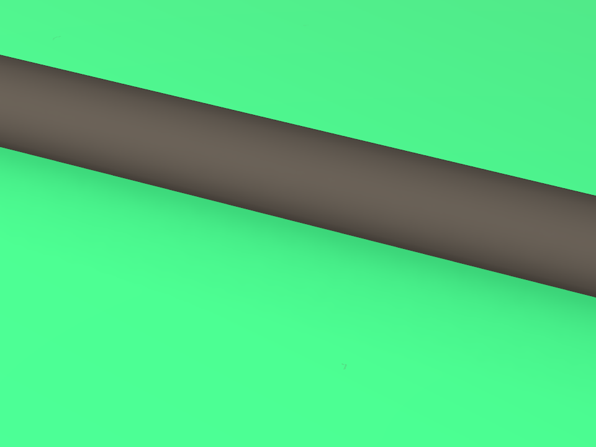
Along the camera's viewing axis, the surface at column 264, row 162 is 530 mm out.
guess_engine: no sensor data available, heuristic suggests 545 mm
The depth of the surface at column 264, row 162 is 530 mm.
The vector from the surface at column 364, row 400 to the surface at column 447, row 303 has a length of 48 mm.
